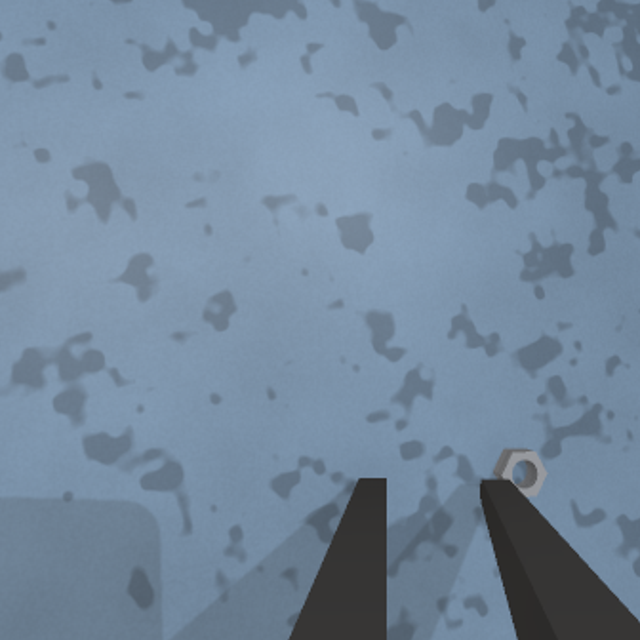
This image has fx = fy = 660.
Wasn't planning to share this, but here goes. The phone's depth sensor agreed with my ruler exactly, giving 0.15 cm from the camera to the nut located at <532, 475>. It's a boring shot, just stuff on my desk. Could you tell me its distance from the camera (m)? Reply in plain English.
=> Roughly 0.15m. The 0.15 cm figure must have the wrong number or unit.
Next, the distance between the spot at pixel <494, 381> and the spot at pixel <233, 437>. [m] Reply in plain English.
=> approx 0.06m
